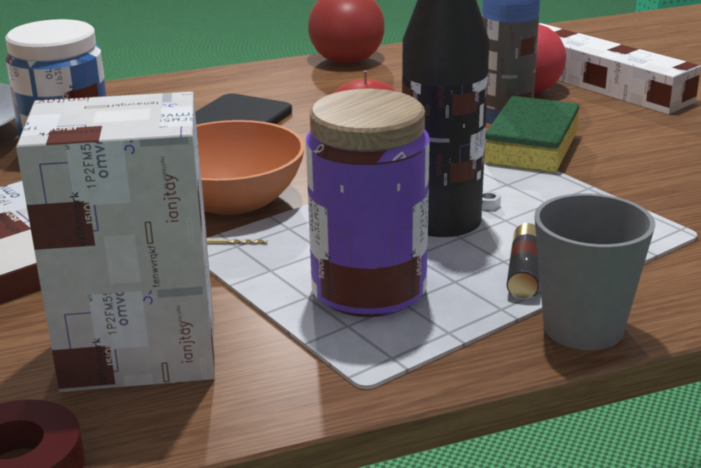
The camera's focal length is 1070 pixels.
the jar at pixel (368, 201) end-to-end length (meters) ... 0.143
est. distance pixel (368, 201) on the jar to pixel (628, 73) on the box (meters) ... 0.466
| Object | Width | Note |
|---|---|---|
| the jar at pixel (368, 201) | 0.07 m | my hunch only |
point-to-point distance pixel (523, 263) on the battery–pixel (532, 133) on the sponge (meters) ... 0.207
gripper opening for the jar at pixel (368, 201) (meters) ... 0.074
